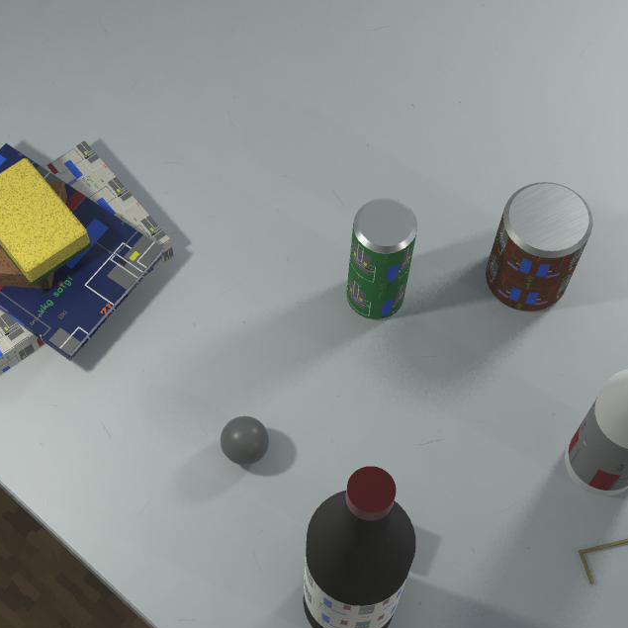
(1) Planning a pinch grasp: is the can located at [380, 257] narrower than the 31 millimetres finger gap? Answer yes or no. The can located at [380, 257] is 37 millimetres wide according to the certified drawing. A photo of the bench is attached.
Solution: No
